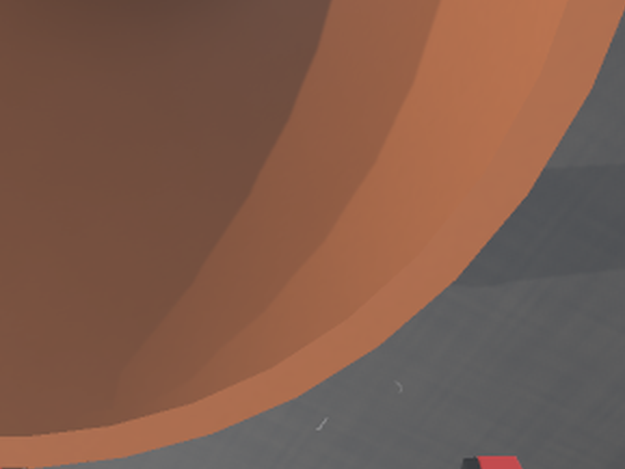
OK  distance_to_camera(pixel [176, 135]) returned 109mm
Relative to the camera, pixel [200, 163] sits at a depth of 100mm.
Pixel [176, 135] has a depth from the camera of 109mm.
